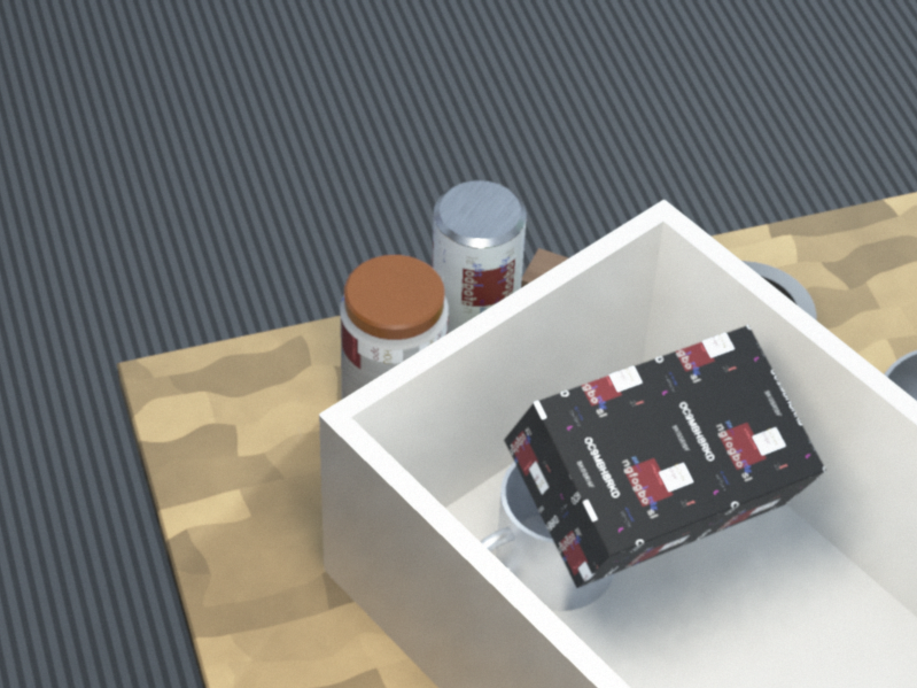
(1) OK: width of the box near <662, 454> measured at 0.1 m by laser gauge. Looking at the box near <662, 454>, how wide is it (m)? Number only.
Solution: 0.1
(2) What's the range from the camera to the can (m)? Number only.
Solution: 1.3
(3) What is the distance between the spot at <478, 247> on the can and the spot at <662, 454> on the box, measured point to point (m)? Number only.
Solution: 0.2
